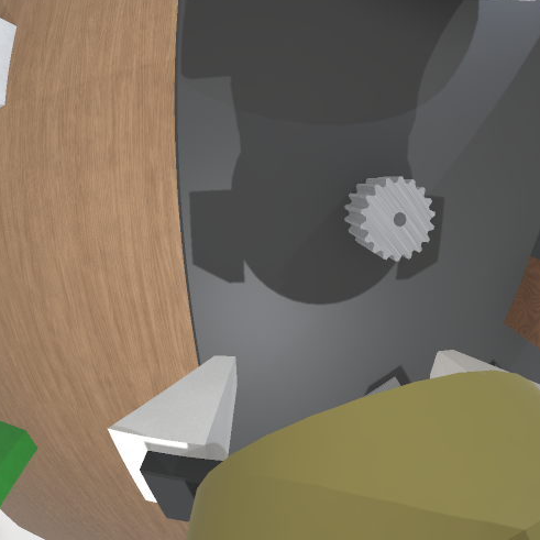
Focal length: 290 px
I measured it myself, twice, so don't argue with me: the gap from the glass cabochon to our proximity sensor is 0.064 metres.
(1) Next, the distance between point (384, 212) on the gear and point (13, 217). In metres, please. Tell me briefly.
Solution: The 3D distance between point (384, 212) on the gear and point (13, 217) comes to 1.27 metres.
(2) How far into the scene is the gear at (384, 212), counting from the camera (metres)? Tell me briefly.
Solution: Measured from the camera, the gear at (384, 212) is 0.1 metres away.
